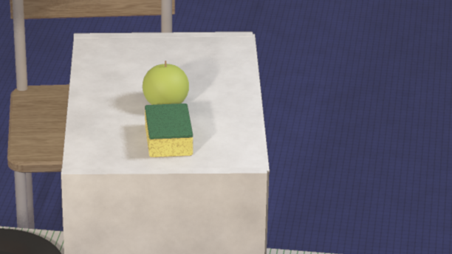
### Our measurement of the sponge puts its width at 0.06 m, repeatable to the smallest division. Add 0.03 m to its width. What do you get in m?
0.09 m

